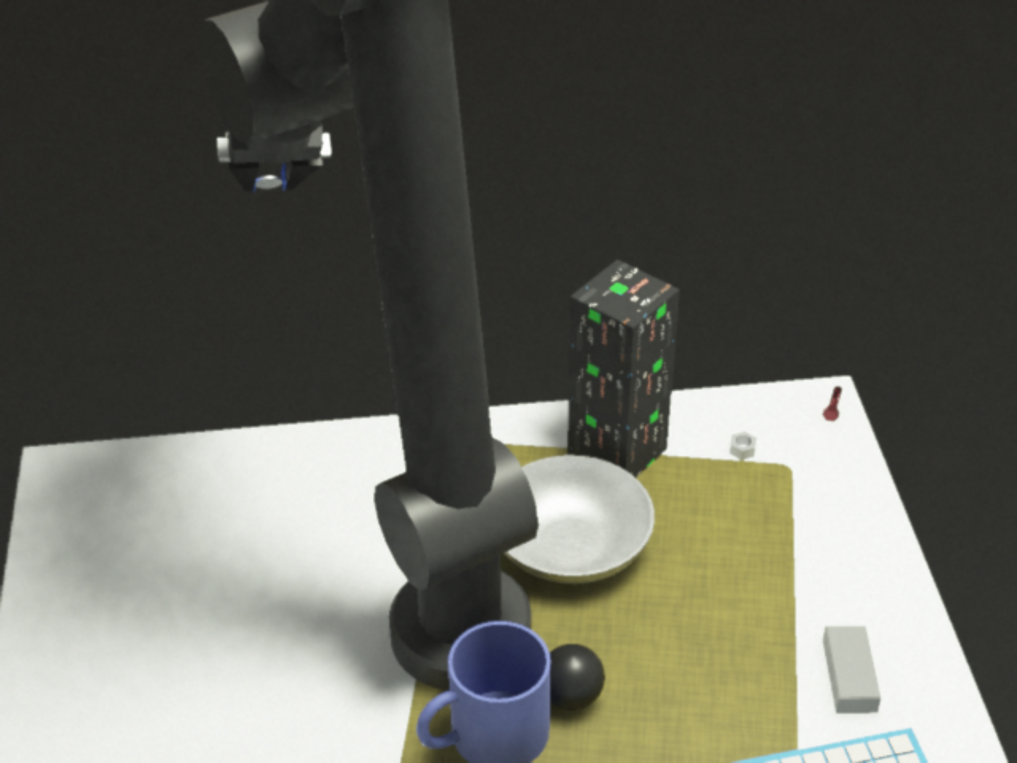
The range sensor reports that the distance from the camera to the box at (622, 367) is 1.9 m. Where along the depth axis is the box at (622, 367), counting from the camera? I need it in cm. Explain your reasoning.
Distance ≈ 190.0 cm (from the question)
No estimate is needed, so the answer is 190.0 cm.
